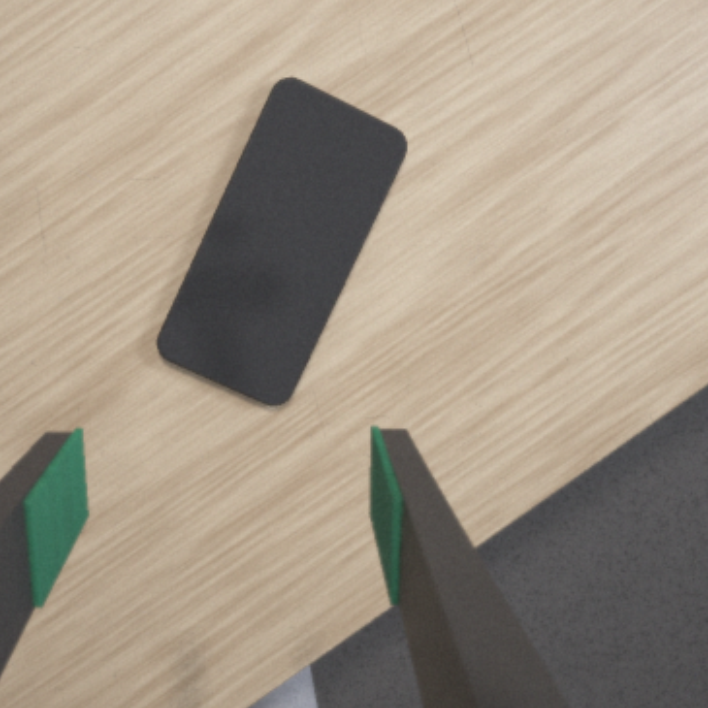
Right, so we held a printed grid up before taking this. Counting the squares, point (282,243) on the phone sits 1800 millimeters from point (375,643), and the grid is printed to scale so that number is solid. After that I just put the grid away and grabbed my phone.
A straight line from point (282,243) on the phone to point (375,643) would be 1800 millimeters long.
